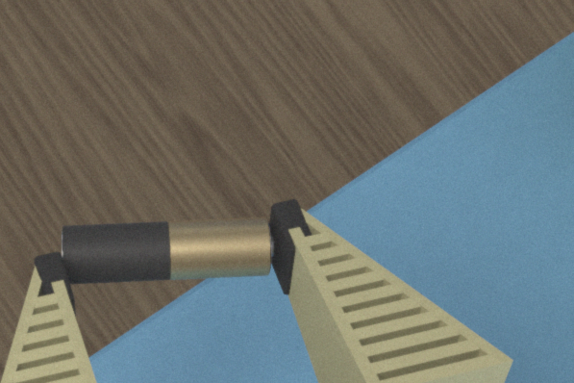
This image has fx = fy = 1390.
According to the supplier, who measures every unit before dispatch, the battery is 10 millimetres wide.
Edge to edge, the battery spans 10 millimetres.
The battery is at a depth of 238 millimetres.
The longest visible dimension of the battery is 36 millimetres.
